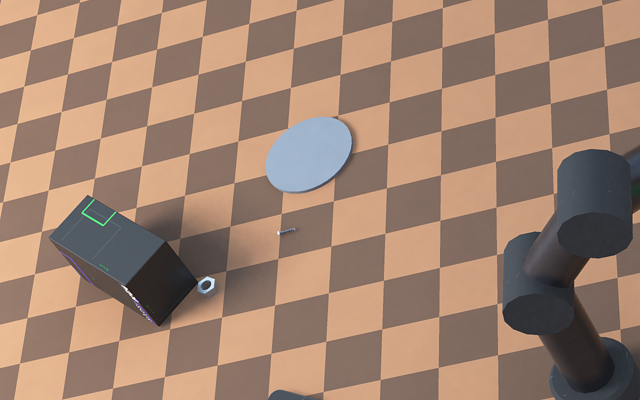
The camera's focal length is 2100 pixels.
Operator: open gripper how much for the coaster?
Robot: around 0.3 feet
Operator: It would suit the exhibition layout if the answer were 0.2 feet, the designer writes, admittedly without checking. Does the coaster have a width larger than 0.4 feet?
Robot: no
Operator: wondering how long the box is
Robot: around 0.5 feet
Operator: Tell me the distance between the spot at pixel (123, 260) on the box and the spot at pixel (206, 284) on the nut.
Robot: around 0.3 feet
